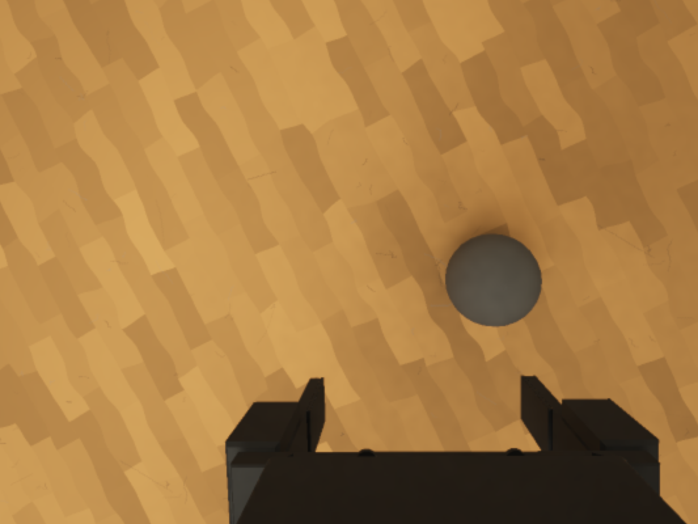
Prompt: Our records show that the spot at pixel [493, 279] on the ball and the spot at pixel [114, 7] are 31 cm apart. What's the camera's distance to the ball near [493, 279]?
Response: The range from the camera to the ball near [493, 279] is 22 cm.

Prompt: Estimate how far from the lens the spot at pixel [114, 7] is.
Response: The spot at pixel [114, 7] sits 29 cm from the camera.

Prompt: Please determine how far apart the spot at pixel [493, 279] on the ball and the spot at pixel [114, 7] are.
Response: The spot at pixel [493, 279] on the ball and the spot at pixel [114, 7] are 31 cm apart.

